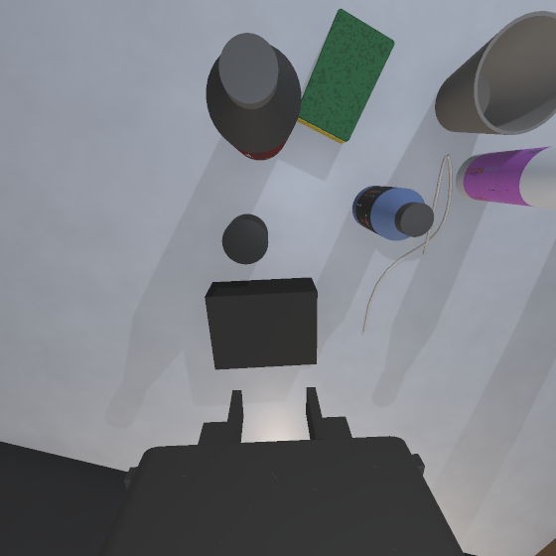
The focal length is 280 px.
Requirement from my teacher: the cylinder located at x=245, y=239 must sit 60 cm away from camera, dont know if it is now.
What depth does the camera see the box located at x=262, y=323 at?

34.8 cm

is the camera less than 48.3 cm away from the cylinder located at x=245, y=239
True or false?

true

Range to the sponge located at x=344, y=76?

28.2 cm

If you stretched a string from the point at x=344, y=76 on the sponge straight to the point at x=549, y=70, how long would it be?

18.4 cm

